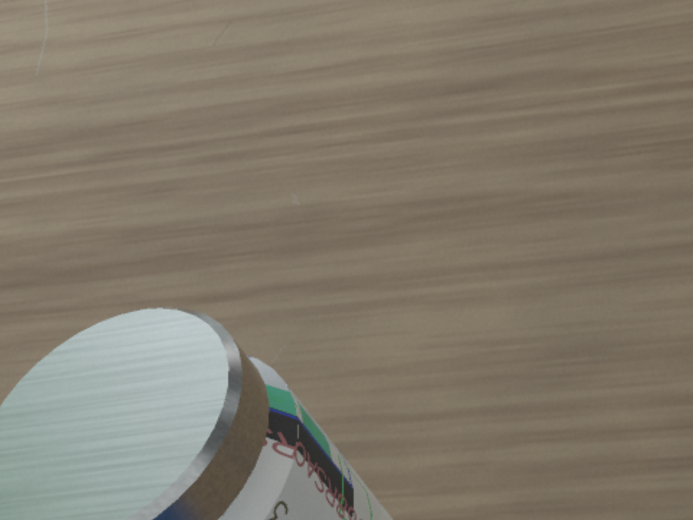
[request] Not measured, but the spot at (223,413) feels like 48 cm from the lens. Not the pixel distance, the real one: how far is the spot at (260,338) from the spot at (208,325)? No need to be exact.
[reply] 23 cm.
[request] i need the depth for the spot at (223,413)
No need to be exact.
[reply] 61 cm.
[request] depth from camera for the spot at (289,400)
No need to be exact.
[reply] 63 cm.
